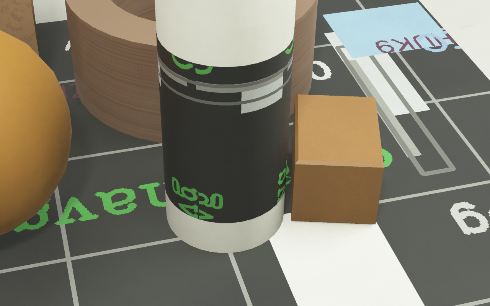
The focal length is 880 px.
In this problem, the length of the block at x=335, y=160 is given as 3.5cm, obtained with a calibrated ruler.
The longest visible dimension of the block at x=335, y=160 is 3.5cm.
